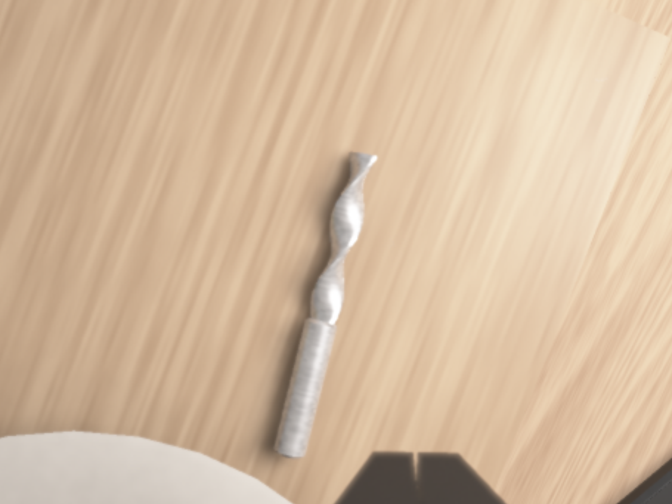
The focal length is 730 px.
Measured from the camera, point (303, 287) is 22.1 centimeters away.
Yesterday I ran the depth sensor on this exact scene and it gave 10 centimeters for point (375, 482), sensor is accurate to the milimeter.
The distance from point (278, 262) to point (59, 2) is 9.3 centimeters.
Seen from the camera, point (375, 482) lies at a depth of 10 centimeters.
